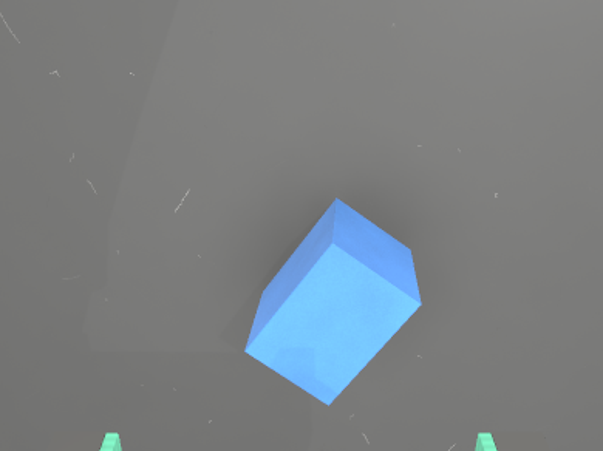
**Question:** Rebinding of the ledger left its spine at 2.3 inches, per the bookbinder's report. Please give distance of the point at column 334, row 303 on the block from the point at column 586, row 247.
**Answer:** 4.4 inches

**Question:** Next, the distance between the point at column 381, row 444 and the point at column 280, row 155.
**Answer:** 5.9 inches

